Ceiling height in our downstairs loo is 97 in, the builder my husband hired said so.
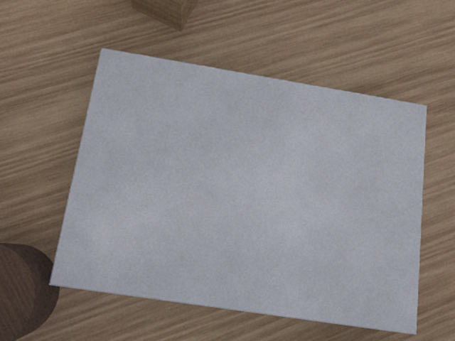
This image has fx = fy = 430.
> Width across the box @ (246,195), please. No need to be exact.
6 in
